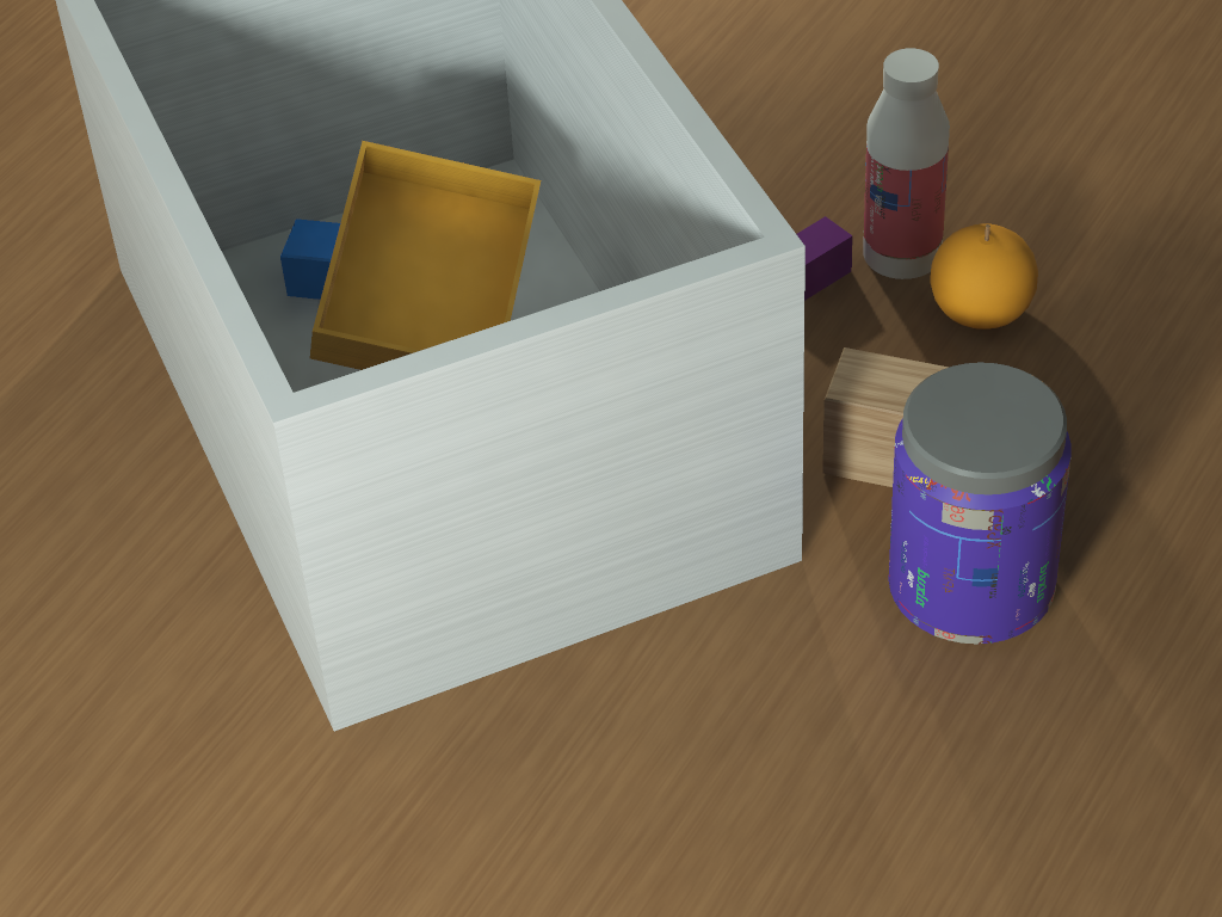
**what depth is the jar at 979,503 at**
~1.26 metres

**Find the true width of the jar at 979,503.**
~0.08 metres

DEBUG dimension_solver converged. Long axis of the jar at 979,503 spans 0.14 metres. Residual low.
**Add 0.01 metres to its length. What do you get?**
0.15 metres

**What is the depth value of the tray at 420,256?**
~1.39 metres

